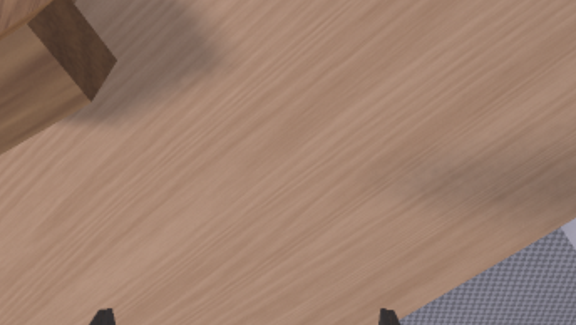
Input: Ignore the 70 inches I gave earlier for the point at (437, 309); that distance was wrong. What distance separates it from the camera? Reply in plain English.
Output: Somewhere near 54.4 inches.
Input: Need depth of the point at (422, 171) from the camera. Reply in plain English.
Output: About 9.2 inches.
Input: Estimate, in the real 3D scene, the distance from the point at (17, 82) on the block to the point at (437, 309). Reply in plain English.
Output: Around 52.9 inches, point to point.
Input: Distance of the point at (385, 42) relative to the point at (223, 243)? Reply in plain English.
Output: About 4.4 inches apart.
